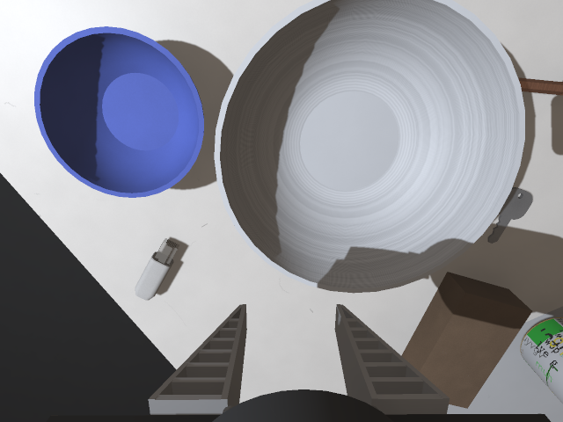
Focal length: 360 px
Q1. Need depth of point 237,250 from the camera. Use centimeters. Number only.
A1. 27.7

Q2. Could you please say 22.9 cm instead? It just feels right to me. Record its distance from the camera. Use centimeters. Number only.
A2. 27.7

